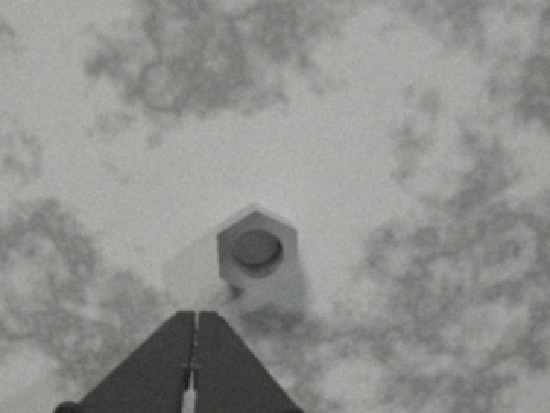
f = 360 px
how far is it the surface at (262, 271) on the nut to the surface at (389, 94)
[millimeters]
71 mm.
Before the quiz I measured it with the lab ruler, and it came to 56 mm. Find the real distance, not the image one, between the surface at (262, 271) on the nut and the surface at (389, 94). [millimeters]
56 mm.
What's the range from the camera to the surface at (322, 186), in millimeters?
101 mm.
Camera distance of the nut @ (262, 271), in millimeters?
97 mm.
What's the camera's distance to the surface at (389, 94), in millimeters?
99 mm.
